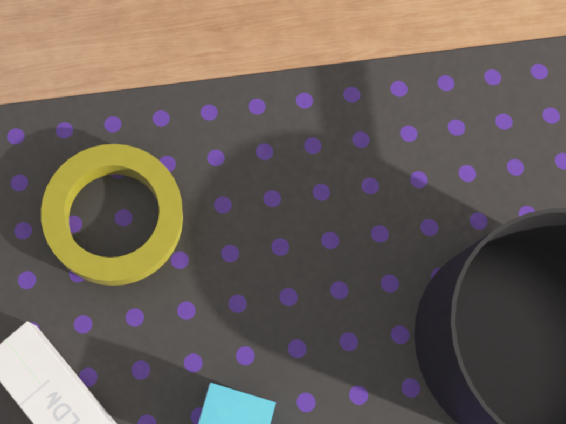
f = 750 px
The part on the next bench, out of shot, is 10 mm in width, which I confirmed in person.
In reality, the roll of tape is 115 mm wide.
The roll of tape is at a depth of 607 mm.
